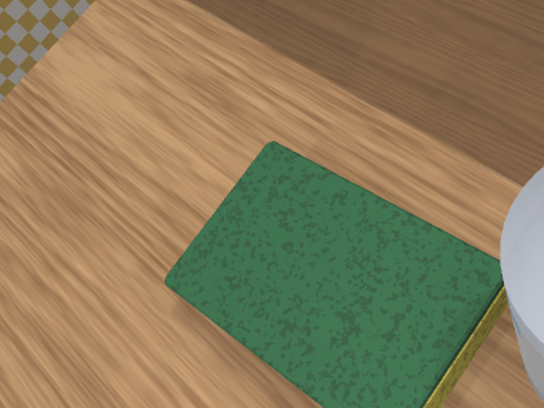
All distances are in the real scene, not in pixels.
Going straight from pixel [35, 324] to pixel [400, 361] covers 19 cm.
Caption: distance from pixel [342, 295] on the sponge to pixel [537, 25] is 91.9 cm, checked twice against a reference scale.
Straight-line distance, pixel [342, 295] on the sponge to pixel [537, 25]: 91.9 cm.
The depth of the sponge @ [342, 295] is 22.4 cm.
